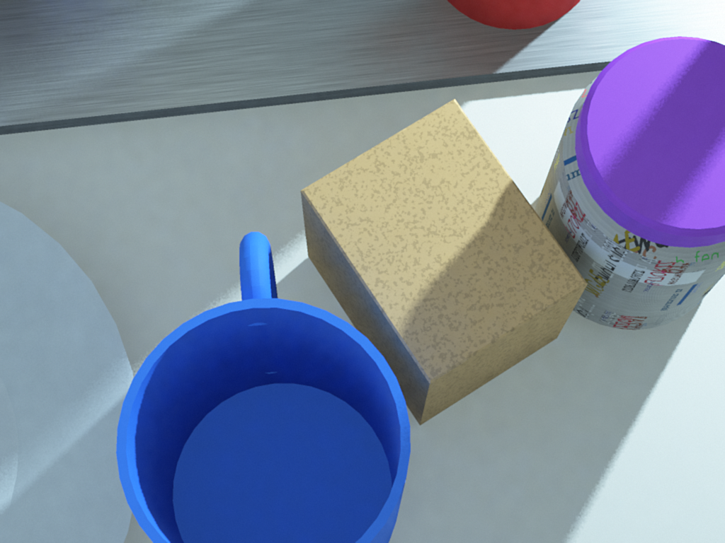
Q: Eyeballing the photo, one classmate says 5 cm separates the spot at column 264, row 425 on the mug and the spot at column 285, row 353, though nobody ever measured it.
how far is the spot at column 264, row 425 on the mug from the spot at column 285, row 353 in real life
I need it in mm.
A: 54 mm
